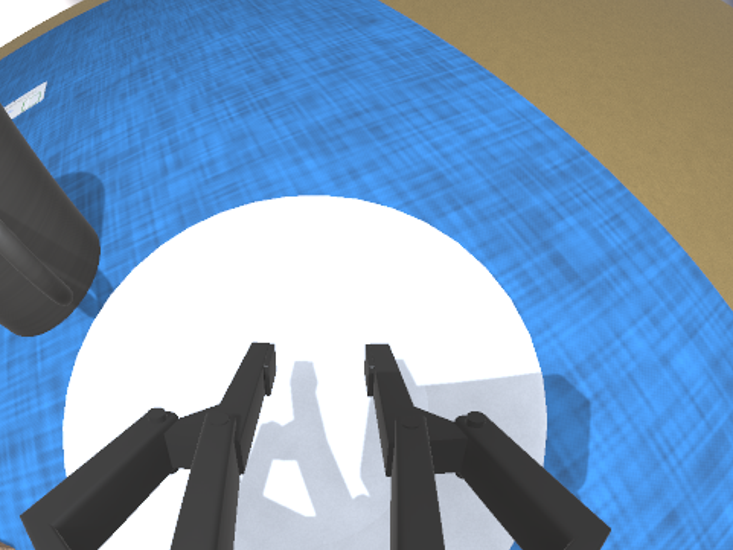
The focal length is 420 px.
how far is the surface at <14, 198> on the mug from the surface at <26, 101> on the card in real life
approximately 35 centimeters
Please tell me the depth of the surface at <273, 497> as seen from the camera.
approximately 14.4 centimeters
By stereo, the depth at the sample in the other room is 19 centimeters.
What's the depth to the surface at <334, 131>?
approximately 25.8 centimeters
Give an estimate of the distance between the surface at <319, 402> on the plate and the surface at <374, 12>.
approximately 36.5 centimeters
